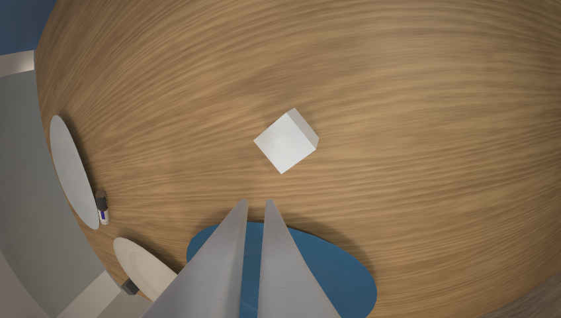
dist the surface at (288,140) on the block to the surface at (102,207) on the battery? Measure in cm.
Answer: 34.1cm.
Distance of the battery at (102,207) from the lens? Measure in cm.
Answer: 25.3cm.
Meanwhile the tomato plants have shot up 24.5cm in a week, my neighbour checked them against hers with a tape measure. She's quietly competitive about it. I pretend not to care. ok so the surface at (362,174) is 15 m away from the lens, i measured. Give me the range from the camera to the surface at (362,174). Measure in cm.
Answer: That 15 m doesn't fit this picture. I'd estimate 14.7cm.
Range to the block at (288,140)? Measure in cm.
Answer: 12.4cm.
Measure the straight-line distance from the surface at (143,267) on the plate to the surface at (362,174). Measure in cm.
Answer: 41.9cm.
